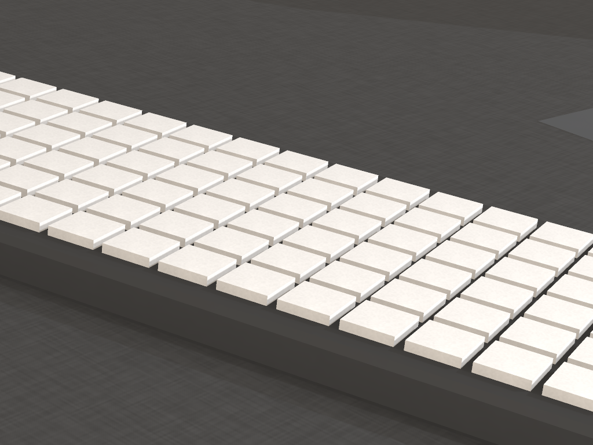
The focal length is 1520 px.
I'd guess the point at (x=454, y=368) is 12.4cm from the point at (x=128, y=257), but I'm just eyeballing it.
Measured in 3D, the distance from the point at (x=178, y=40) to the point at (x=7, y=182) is 25.4cm.
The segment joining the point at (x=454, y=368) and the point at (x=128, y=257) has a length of 10.1cm.
